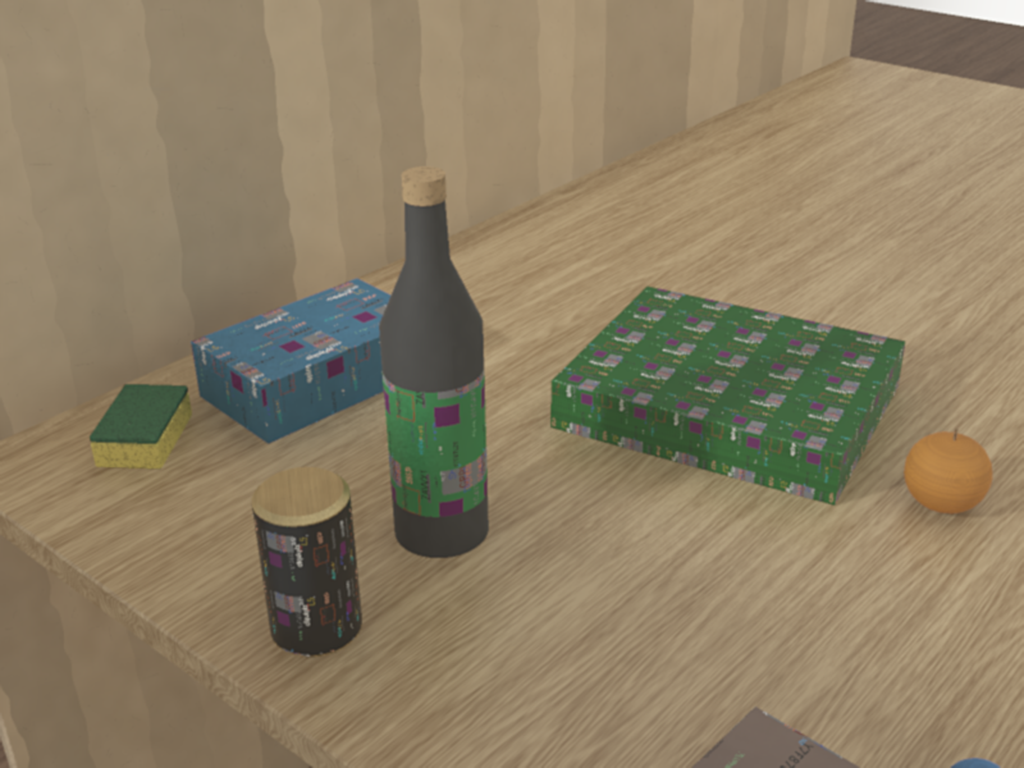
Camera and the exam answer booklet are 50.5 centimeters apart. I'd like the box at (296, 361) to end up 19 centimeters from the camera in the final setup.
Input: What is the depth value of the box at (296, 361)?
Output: roughly 111.5 centimeters
